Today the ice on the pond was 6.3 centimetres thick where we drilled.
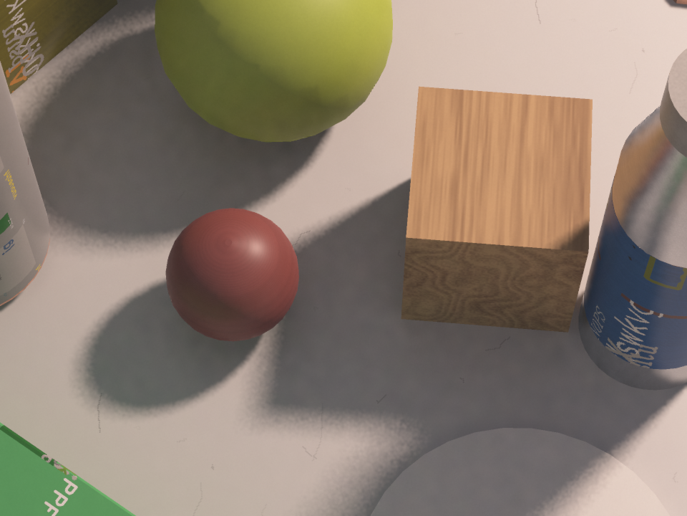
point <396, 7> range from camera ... 59 centimetres.
